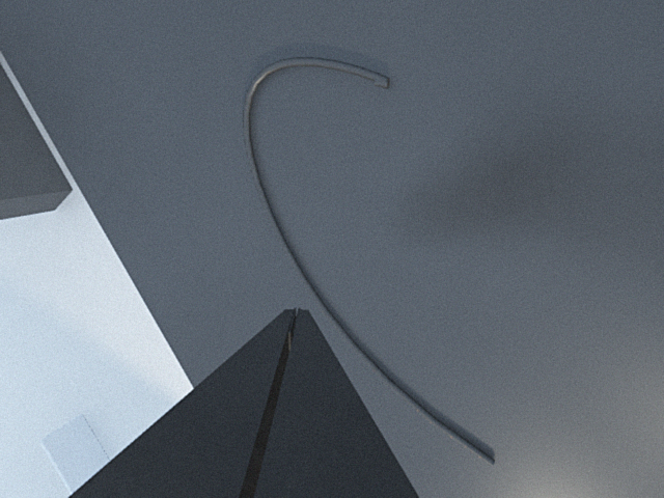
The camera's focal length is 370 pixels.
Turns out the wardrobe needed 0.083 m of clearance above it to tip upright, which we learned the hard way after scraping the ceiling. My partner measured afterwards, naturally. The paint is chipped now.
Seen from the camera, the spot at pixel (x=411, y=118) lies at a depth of 0.162 m.
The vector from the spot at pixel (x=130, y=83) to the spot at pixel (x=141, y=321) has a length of 1.538 m.
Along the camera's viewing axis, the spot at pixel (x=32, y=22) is 0.245 m out.
